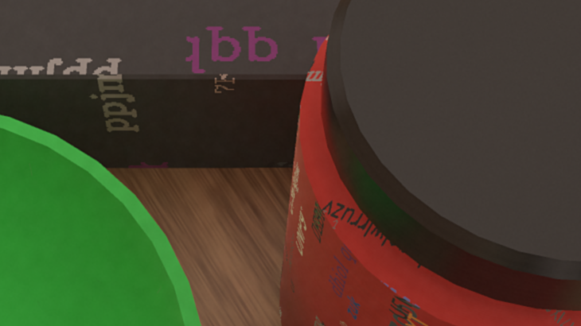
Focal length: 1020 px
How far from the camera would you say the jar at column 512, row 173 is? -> 0.15 meters.
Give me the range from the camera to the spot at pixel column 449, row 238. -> 0.146 meters.
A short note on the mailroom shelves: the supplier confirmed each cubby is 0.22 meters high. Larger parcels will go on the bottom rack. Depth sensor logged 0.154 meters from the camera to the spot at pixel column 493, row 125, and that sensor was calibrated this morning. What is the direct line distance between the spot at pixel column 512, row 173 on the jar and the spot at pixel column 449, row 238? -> 0.014 meters.
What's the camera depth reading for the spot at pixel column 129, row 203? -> 0.203 meters.
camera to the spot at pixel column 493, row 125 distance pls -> 0.154 meters.
